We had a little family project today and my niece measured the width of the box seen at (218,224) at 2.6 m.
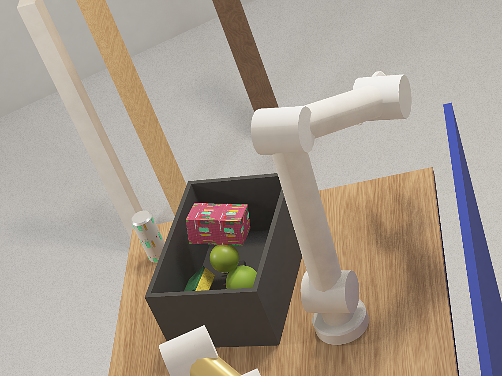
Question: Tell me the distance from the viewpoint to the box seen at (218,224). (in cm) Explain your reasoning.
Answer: 2.6 m can't be right, so I'll go by the picture.
Actual size ~ 9.4 cm
Endpoints: (217, 244), (218, 203)
Apparent size = sqrt((218 - 217)**2 + (244 - 203)**2) = 41 px
Focal length ~ 1230 px
Depth = focal length * actual size / apparent size = 1230 * 9.4 / 41 = 282.0 cm
